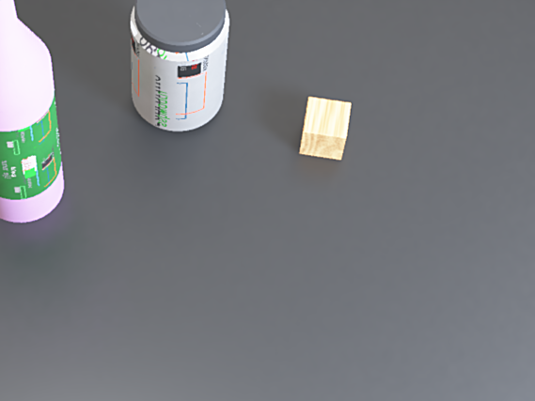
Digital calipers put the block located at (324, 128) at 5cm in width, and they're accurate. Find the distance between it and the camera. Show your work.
Actual size = 5.0 cm, as given
Opposite edges: (303, 125), (346, 131)
Apparent size = √((346 − 303)² + (131 − 125)²) = 43 px
Focal length ≈ 1420 px
Depth = focal length × actual size / apparent size = 1420 × 5.0 / 43 = 165.1 cm
